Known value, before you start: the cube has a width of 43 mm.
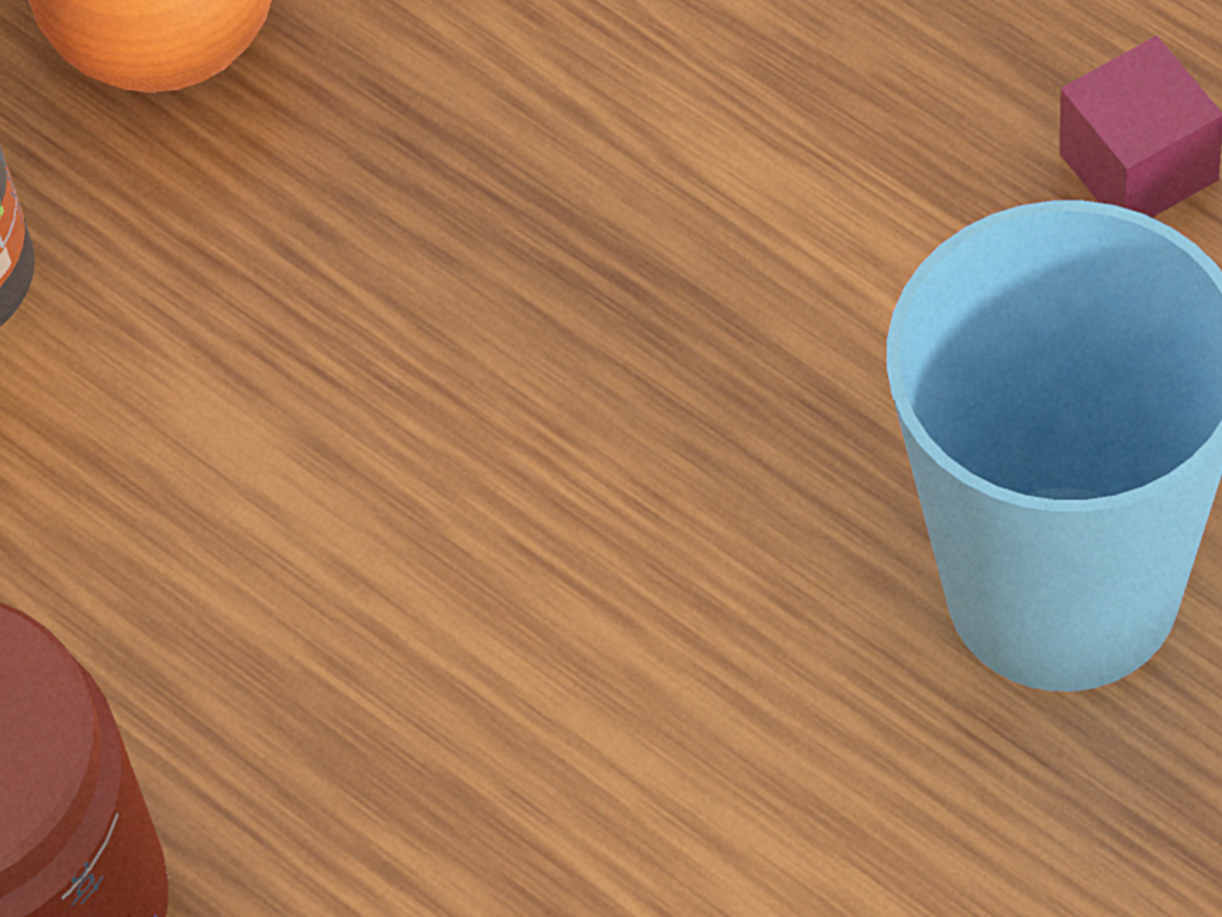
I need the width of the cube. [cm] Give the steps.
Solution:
Actual size ≈ 4.3 cm (from the question)
Answer: 4.3 cm
